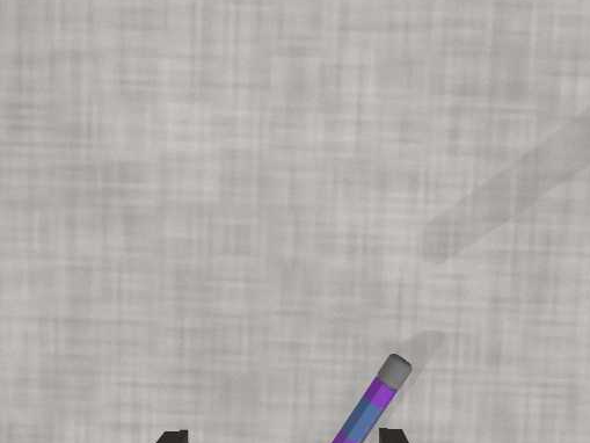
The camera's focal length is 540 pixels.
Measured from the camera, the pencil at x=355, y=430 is 189 millimetres away.
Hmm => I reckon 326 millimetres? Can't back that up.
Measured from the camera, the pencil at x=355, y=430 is 189 millimetres away.
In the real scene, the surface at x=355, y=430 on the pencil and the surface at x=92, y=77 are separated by 155 millimetres, point to point.
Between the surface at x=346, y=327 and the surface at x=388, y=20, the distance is 109 millimetres.
